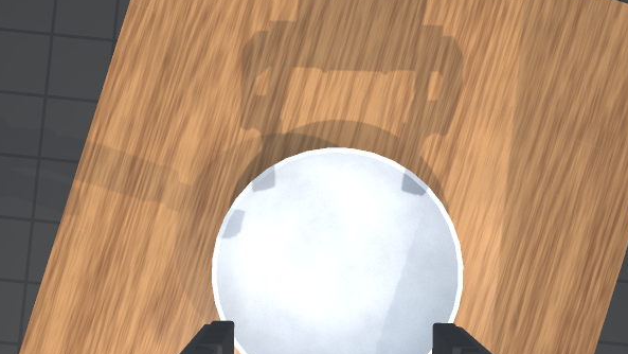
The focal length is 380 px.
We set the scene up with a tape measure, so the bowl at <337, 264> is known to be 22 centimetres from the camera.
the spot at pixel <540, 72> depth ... 22 centimetres
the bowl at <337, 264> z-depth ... 22 centimetres
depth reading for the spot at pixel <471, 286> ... 22 centimetres
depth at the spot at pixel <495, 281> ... 22 centimetres
